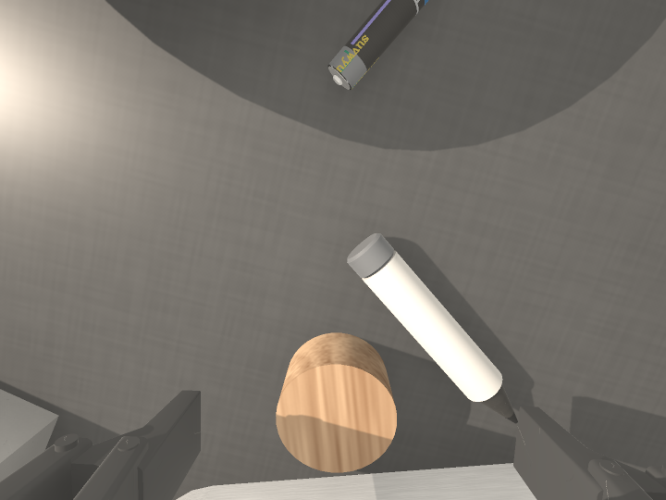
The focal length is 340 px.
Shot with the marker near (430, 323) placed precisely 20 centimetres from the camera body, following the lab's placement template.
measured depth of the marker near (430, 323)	20 centimetres
